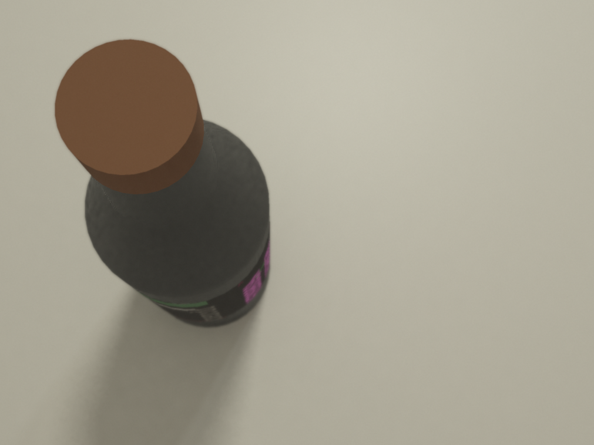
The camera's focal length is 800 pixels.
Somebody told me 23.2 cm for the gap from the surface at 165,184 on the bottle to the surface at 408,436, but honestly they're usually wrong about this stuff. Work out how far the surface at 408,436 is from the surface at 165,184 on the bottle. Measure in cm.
24.3

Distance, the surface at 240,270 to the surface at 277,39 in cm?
19.8

